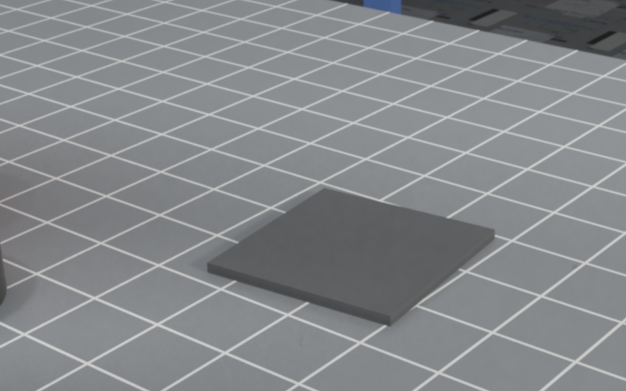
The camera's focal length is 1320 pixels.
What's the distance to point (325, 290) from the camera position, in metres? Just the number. 0.415
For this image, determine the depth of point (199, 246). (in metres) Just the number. 0.455
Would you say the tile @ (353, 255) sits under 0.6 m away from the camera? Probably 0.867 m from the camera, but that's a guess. yes
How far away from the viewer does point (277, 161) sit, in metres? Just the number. 0.521
